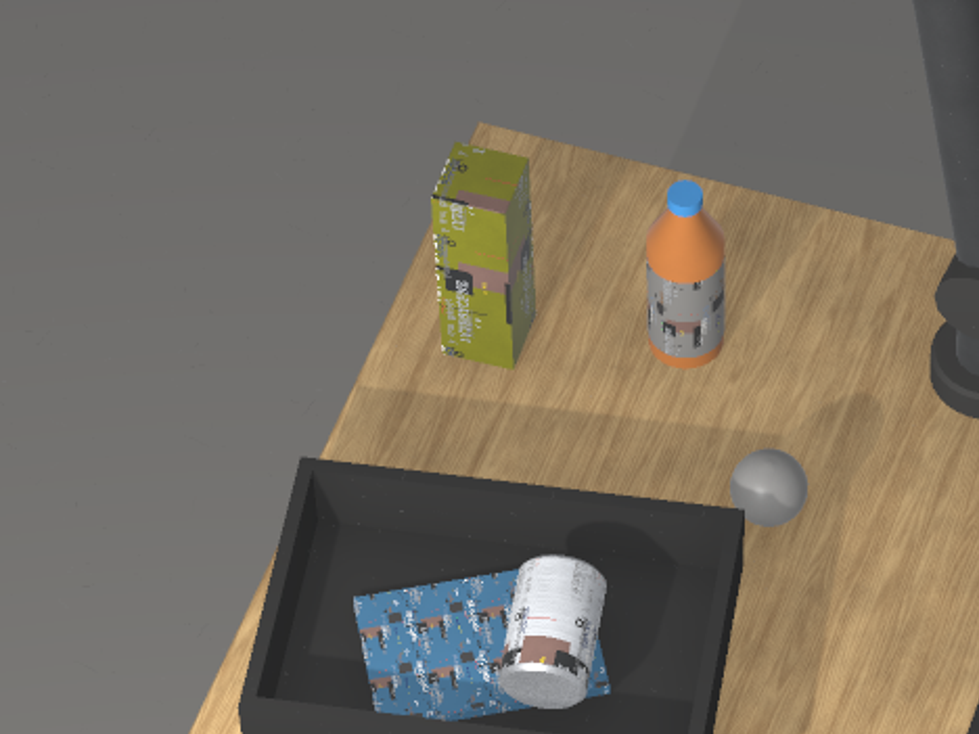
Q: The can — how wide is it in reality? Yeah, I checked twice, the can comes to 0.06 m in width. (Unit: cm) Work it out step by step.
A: Actual size ~ 6.0 cm (given)
No estimate is needed, so the answer is 6.0 cm.
